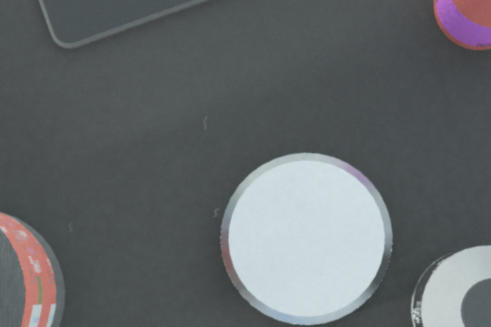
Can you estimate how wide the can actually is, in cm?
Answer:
8.4 cm
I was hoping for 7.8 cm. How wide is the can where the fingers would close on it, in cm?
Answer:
8.4 cm
